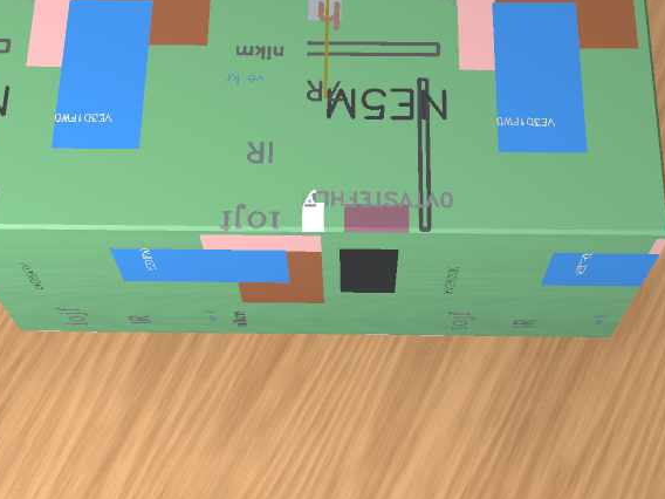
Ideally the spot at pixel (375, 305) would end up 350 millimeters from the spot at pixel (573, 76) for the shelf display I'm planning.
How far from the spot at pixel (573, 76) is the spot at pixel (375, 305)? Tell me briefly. I get 75 millimeters.
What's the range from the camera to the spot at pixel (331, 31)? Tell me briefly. About 283 millimeters from the camera.
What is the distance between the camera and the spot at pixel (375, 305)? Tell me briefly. Estimated at 304 millimeters.
